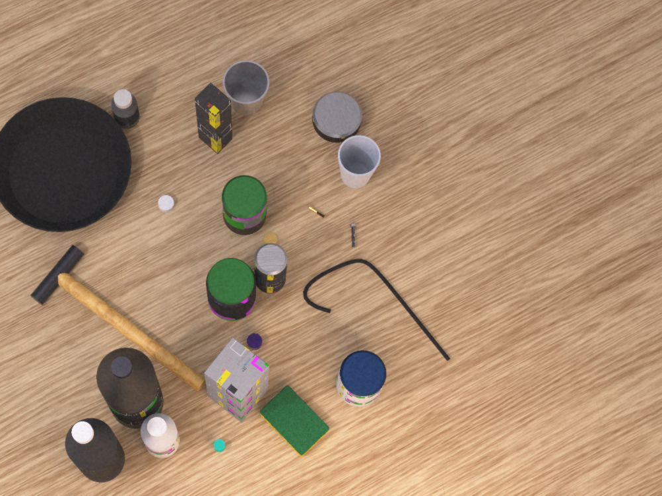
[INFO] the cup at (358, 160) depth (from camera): 265 centimeters.
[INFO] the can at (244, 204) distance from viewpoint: 253 centimeters.
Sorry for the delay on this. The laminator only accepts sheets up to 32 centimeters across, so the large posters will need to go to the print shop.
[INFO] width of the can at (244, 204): 7 centimeters.
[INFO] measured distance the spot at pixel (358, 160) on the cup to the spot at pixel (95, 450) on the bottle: 70 centimeters.
